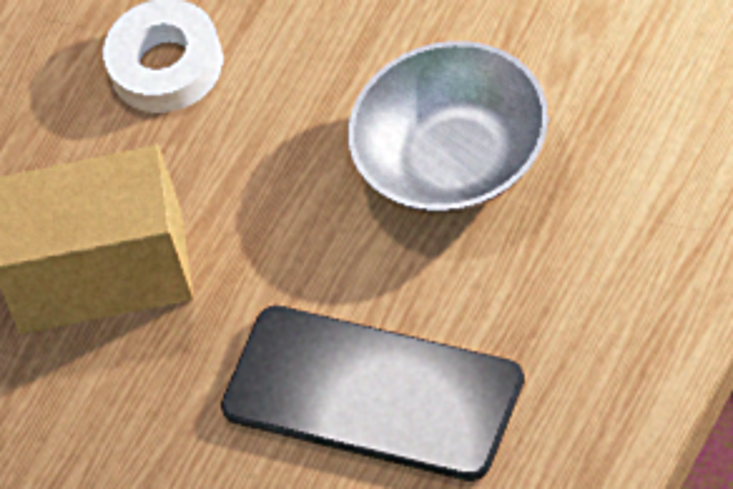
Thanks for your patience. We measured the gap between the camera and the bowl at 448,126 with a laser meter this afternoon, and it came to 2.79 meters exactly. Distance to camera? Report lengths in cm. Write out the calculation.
Depth ~ 279.0 cm (your figure)
So the depth is 279.0 cm.
